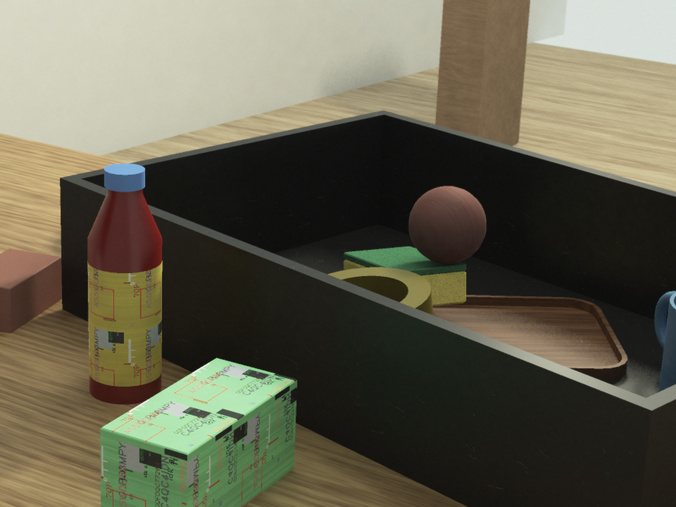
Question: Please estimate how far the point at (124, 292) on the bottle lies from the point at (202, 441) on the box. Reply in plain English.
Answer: My estimate is 211 millimetres.

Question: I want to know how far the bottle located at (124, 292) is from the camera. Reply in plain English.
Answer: 1149 millimetres or so.

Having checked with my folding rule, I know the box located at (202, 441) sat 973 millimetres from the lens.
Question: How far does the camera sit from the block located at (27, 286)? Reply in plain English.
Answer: 1315 millimetres from the camera.

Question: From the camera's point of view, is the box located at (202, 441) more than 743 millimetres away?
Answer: Yes.

